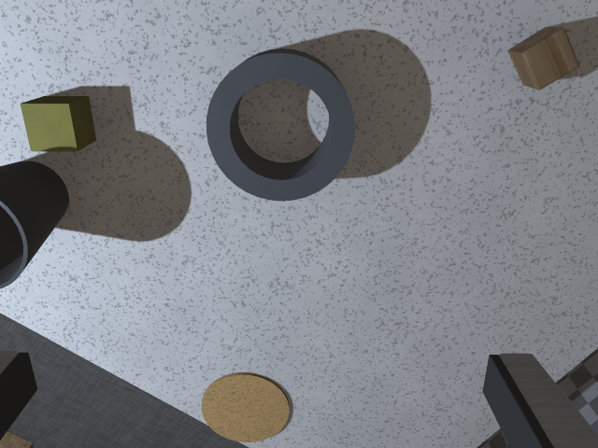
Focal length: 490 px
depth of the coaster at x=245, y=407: 52.7 centimetres.
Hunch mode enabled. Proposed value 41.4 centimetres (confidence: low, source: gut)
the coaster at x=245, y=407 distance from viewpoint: 52.7 centimetres.
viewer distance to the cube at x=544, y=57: 35.5 centimetres.
